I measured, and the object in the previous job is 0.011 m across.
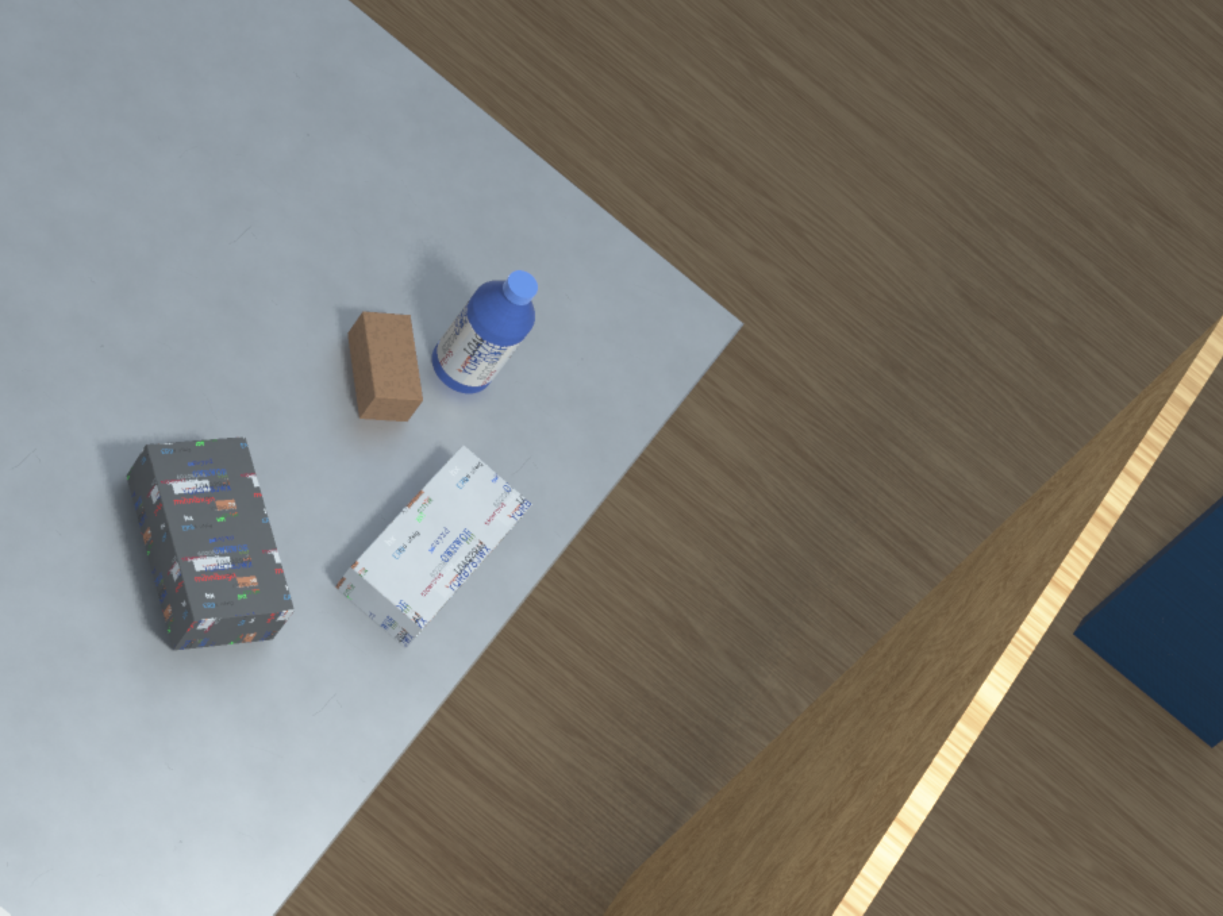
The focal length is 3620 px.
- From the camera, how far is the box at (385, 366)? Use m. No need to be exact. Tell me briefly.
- Approximately 3.4 m.
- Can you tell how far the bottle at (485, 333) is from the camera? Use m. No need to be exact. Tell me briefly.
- 3.4 m.
